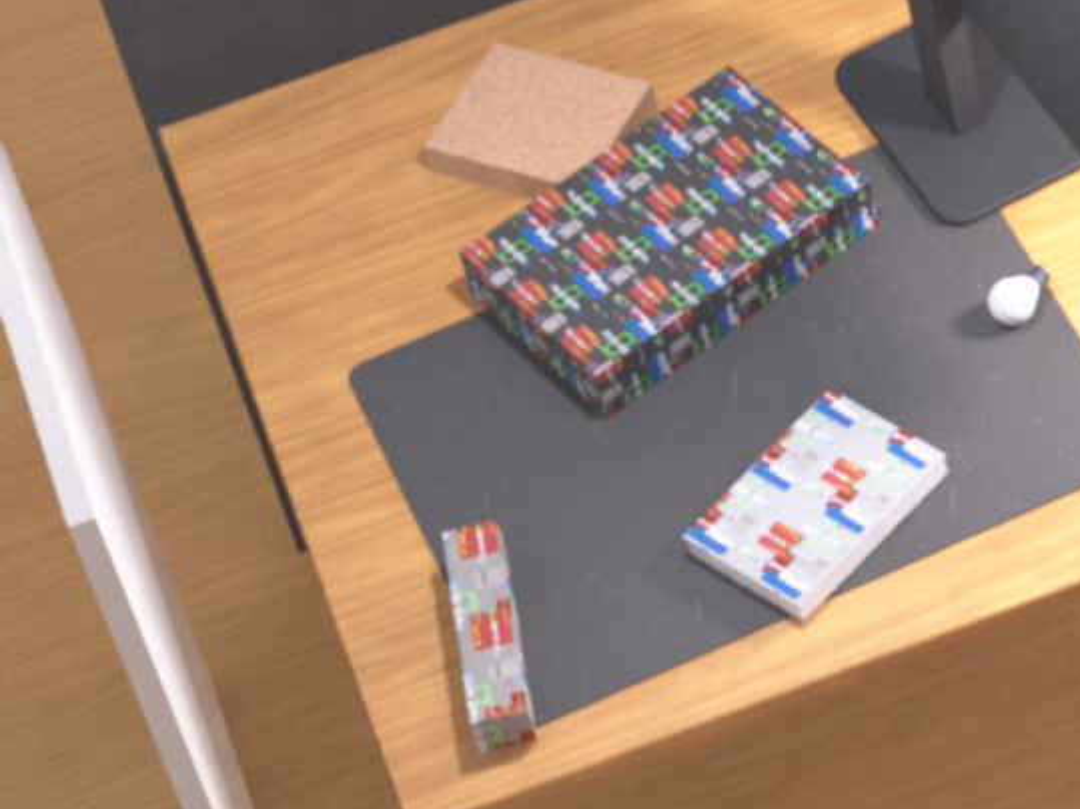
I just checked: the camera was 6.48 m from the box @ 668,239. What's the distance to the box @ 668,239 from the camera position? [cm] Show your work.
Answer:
Depth = 648.0 cm (as stated)
Answer: 648.0 cm
